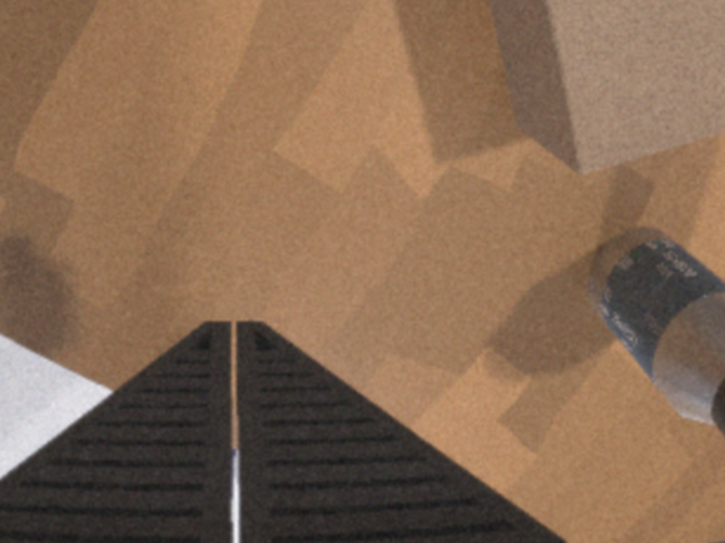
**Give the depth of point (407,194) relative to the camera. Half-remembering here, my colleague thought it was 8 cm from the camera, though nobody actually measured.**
29 cm

